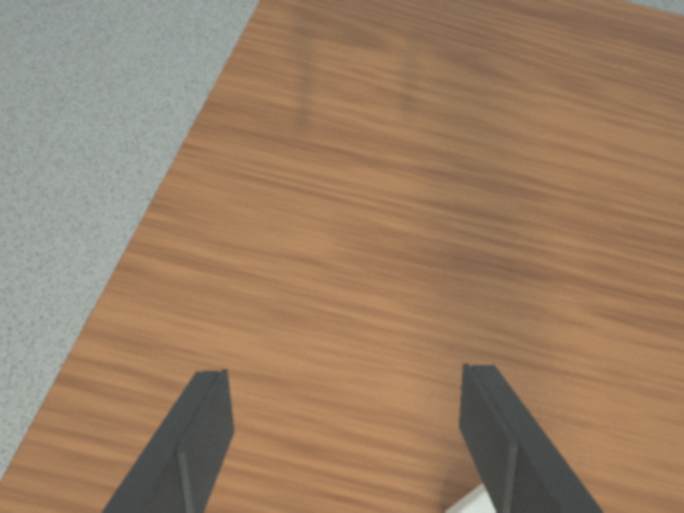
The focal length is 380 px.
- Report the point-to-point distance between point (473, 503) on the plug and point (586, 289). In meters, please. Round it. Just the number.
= 0.18
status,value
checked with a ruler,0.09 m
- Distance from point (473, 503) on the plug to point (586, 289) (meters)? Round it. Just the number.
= 0.09
